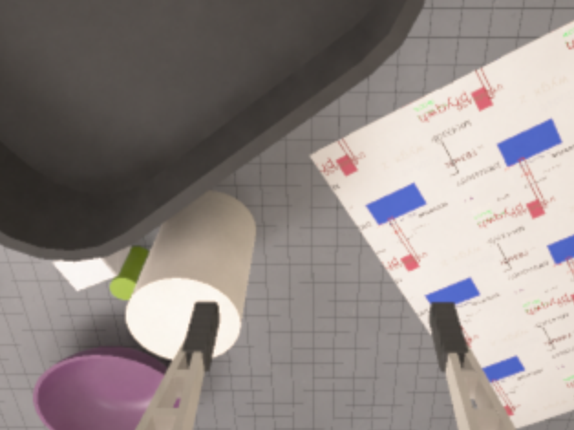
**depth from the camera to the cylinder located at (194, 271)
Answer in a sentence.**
The range from the camera to the cylinder located at (194, 271) is 27.9 cm.

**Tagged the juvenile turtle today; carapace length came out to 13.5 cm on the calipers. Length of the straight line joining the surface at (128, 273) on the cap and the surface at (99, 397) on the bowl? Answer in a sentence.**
The surface at (128, 273) on the cap and the surface at (99, 397) on the bowl are 15.3 cm apart.

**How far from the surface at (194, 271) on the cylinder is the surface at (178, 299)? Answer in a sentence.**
As the crow flies, the surface at (194, 271) on the cylinder to the surface at (178, 299) is 1.6 cm.

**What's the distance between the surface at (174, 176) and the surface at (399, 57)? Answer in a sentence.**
In the real scene, the surface at (174, 176) and the surface at (399, 57) are separated by 13.7 cm, point to point.

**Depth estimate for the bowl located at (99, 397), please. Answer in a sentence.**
The bowl located at (99, 397) has a depth from the camera of 44.7 cm.

